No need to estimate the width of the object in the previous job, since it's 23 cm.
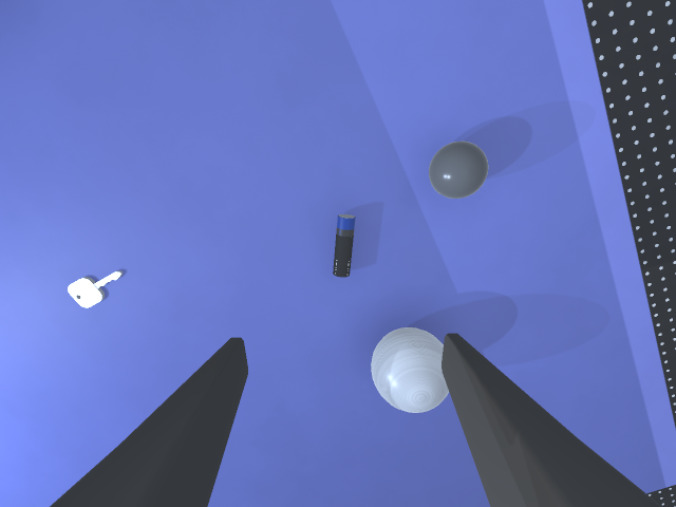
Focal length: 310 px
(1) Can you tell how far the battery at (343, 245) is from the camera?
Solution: 24.7 cm.
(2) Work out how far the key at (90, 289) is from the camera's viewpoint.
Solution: 27.2 cm.
